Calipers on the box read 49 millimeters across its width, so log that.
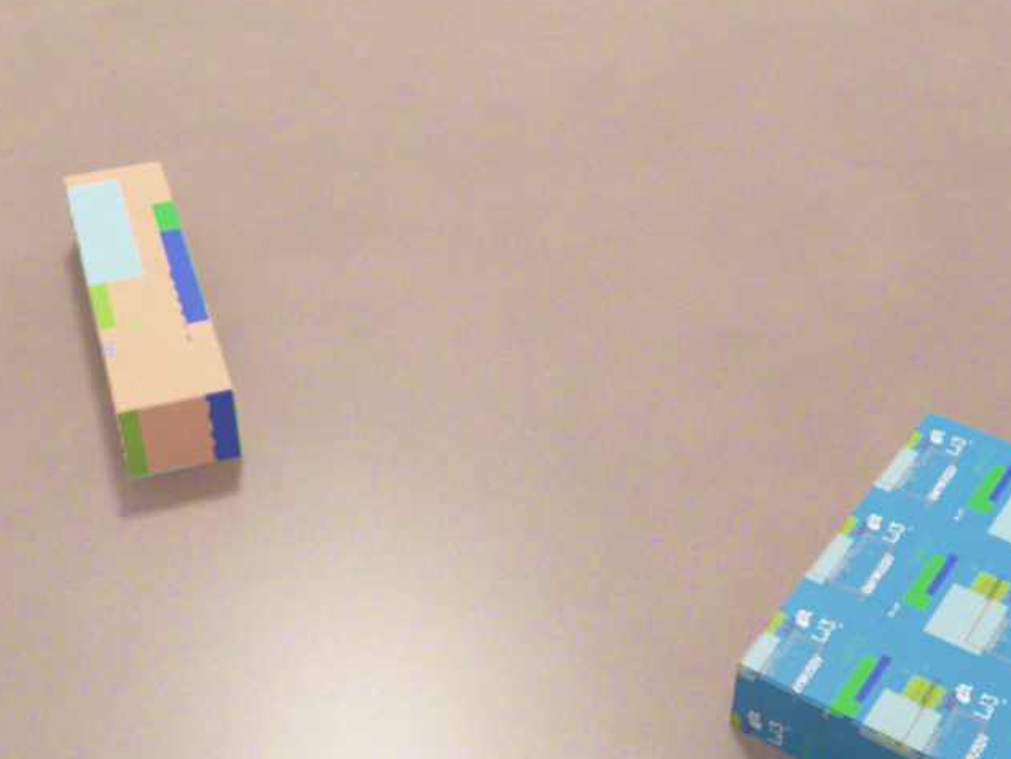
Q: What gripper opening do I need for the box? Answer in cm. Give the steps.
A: Real span = 4.9 cm (your figure)
There's nothing to calculate: the width is 4.9 cm.
